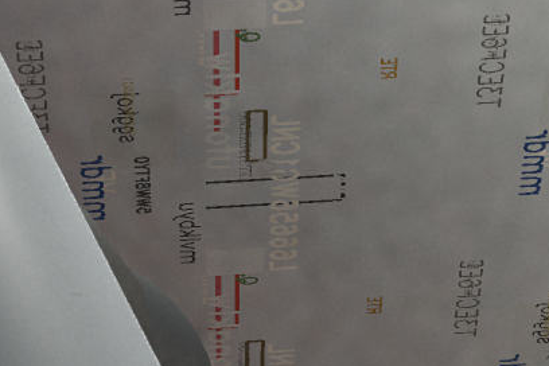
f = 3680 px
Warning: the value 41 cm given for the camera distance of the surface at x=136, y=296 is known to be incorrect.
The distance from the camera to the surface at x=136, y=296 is 49.1 cm.
